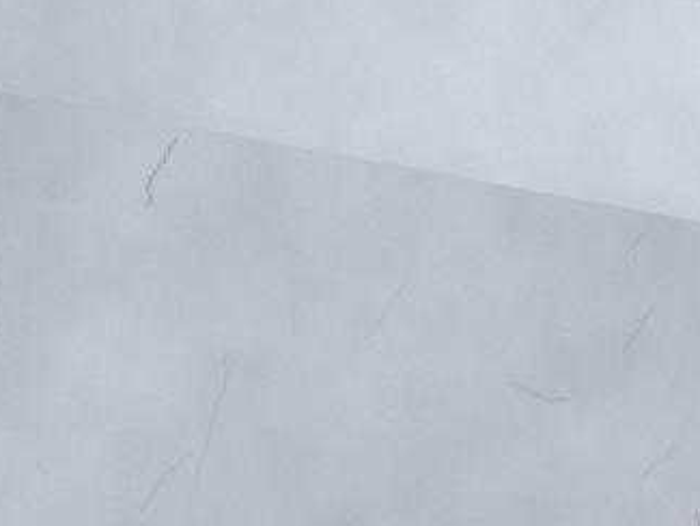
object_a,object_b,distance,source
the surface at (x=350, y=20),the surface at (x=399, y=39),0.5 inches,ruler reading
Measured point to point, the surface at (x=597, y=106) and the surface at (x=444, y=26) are 1.6 inches apart.
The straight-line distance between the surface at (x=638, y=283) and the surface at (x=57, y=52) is 5.8 inches.
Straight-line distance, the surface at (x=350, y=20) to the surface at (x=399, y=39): 0.5 inches.
